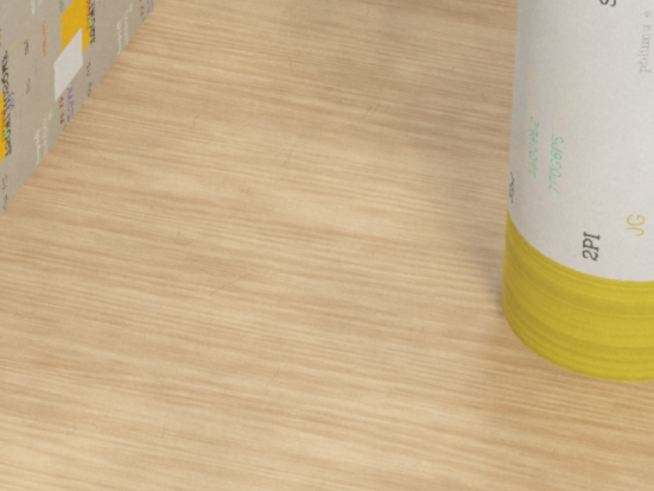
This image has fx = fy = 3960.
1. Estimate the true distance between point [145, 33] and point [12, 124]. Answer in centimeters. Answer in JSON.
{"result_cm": 11}
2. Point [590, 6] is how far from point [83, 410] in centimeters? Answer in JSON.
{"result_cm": 20}
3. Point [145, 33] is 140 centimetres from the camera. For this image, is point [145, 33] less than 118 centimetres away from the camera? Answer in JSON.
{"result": false}
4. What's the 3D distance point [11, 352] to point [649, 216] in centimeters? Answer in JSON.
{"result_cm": 21}
